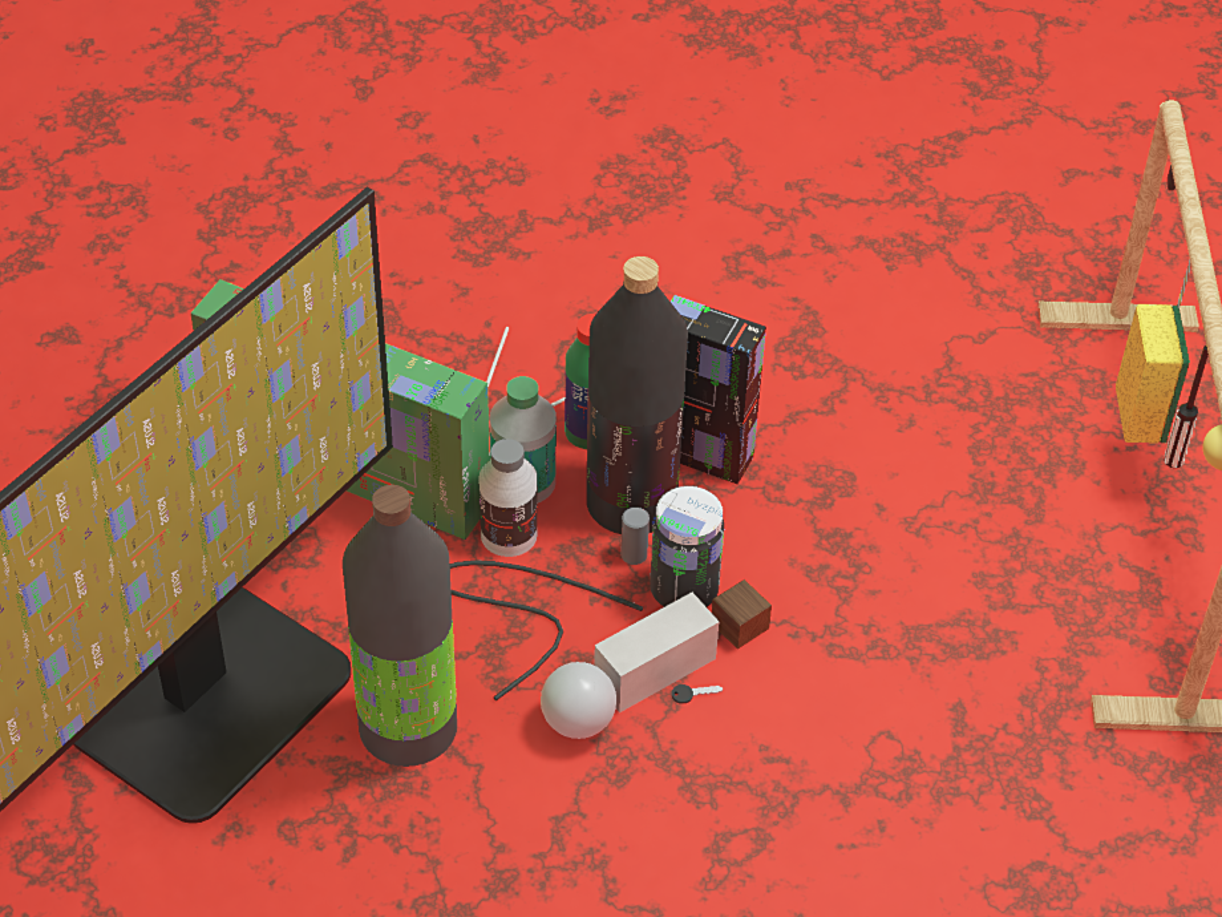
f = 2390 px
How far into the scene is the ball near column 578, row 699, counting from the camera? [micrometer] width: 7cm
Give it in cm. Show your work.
True span ≈ 7.0 cm (from the question)
Endpoints: (552, 726), (605, 674)
Apparent span = √((605 − 552)² + (726 − 674)²) = 74 px
Depth = focal length × true span ÷ apparent span = 2390 × 7.0 ÷ 74 = 226.1 cm
